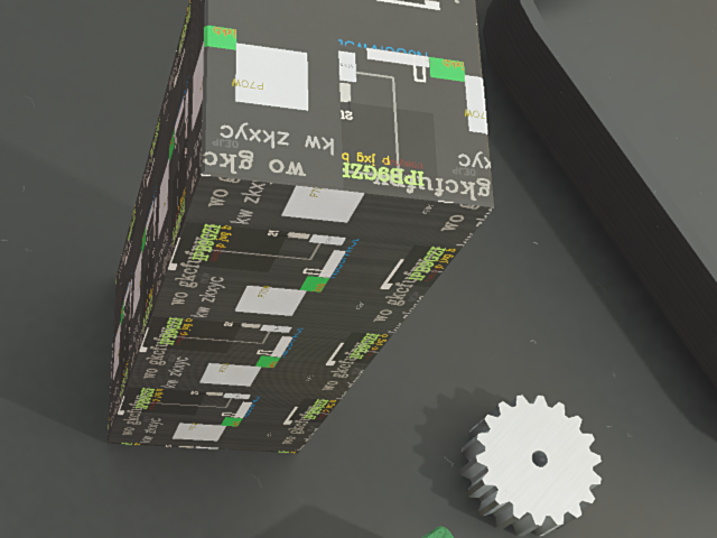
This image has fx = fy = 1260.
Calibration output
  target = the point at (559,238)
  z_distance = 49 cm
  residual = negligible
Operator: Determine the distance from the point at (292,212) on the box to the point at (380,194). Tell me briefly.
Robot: 2 cm
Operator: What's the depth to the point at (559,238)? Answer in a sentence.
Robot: It's 49 cm, as stated.
